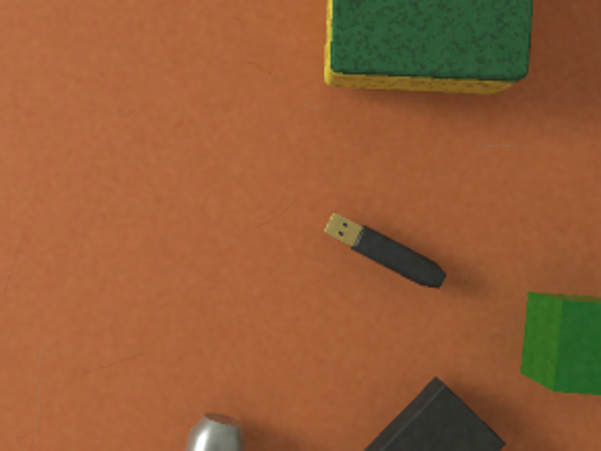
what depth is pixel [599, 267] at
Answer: 30.5 centimetres
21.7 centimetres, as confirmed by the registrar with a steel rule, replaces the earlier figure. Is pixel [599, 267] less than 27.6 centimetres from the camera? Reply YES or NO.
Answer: YES
